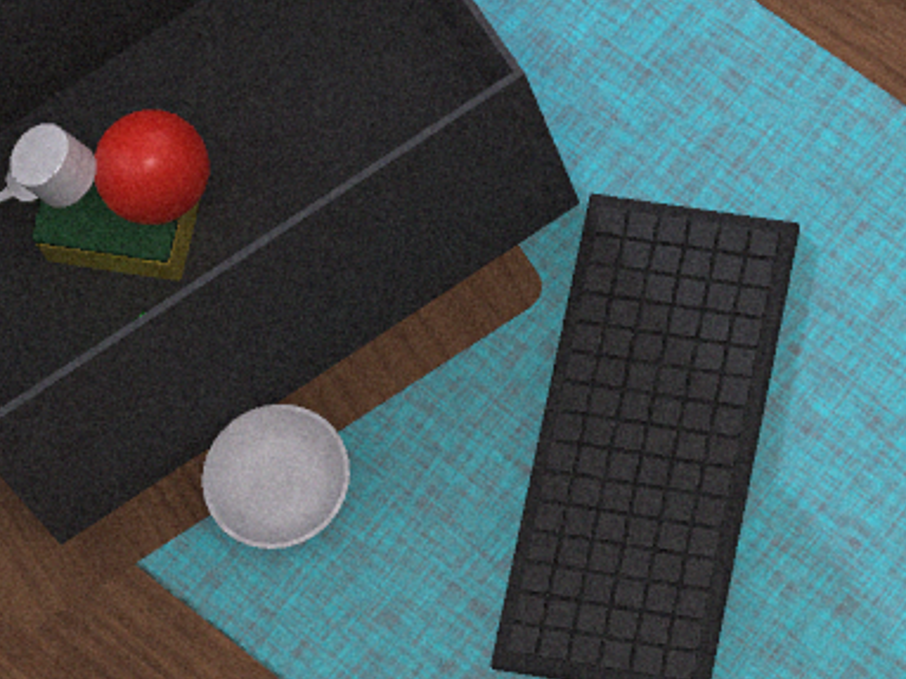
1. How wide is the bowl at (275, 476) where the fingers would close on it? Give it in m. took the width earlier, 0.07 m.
0.07 m
